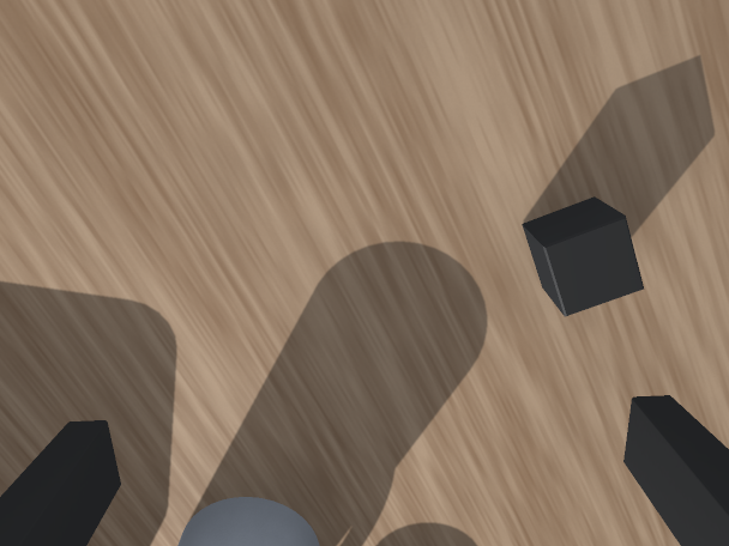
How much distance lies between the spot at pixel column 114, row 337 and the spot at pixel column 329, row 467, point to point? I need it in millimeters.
121 millimetres
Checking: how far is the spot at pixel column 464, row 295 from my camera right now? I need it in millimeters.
255 millimetres
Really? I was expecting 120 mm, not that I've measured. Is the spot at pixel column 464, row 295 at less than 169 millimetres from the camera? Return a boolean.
false
